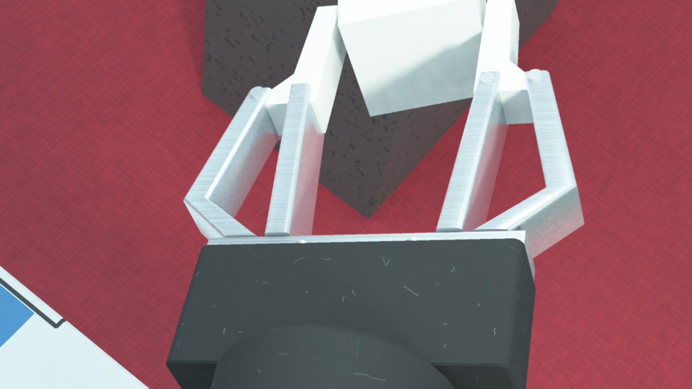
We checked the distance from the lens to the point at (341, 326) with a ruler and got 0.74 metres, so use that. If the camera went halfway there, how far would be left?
0.37 metres
